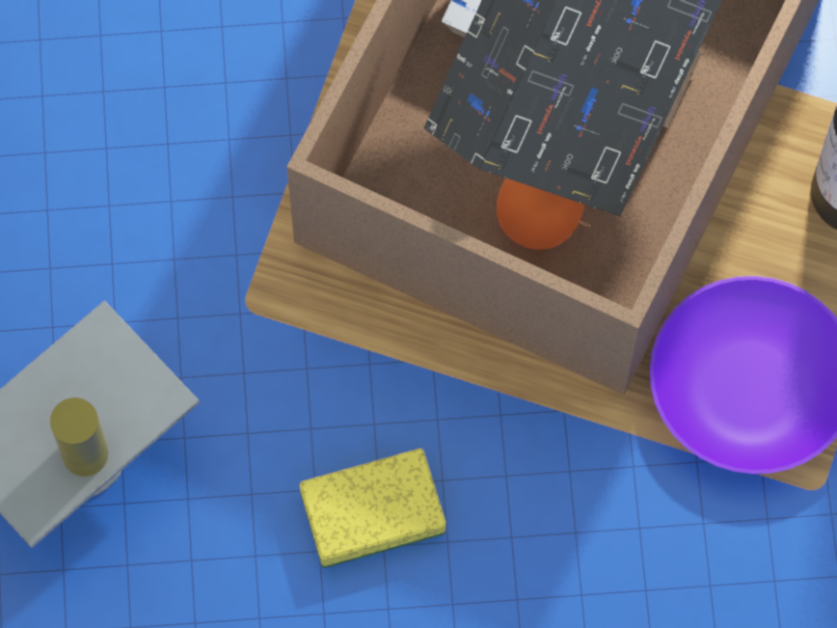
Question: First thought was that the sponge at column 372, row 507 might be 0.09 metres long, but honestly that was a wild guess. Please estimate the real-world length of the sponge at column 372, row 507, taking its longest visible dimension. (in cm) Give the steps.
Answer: Distance from the camera: about 256.4 cm
Endpoints: (309, 525), (435, 490)
Span in the image = sqrt((435 - 309)^2 + (525 - 490)^2) = 131 px
Focal length: about 3230 px
Real span = distance from the camera * span in the image / focal length = 256.4 * 131 / 3230 = 10.4 cm
